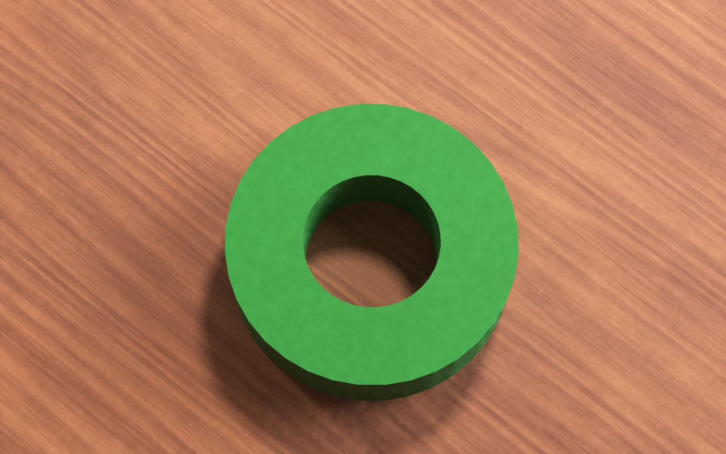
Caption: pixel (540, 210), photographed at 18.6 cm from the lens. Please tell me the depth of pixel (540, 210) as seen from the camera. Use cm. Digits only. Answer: 18.6
